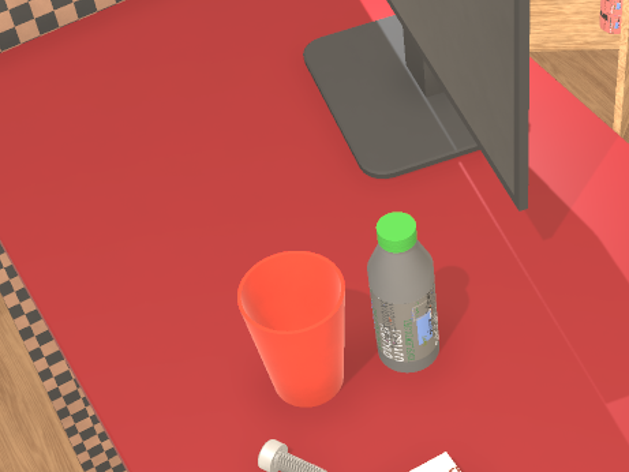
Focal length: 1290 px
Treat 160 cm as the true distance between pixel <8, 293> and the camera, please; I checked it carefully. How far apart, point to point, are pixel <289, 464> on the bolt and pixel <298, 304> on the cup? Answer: Straight line: 13 cm.
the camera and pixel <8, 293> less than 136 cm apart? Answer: No.
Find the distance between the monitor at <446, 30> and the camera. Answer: The depth is 106.5 cm.
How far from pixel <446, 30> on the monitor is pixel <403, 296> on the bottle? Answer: 24.1 cm
